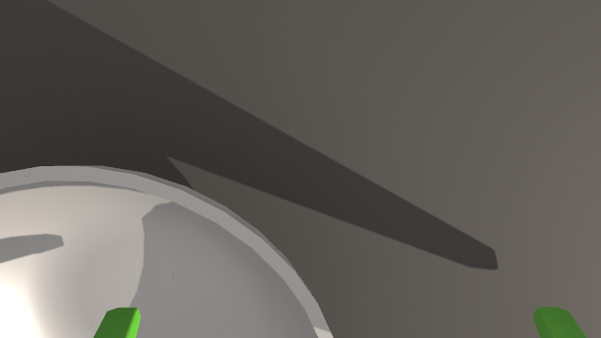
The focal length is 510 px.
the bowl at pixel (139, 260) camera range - 13.3 centimetres
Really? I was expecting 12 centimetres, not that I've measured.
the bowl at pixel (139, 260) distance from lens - 13.3 centimetres
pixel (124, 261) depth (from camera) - 13.4 centimetres
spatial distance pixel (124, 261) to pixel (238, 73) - 5.9 centimetres
